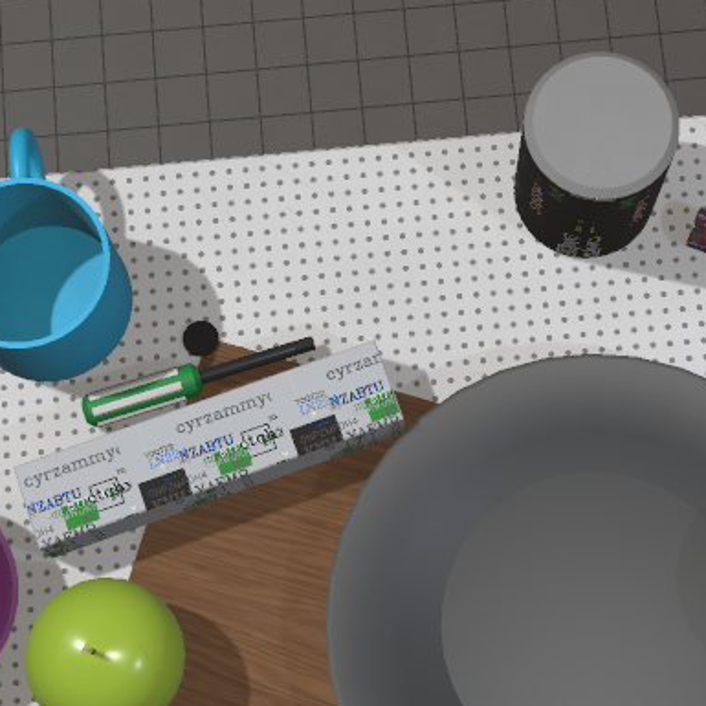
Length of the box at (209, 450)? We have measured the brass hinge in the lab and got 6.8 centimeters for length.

Along its longest axis, the box at (209, 450) measures 18.8 centimeters.

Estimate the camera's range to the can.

The camera sees the can at a depth of 90.4 centimeters.

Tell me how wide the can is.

Measured across, the can comes to 7 centimeters.

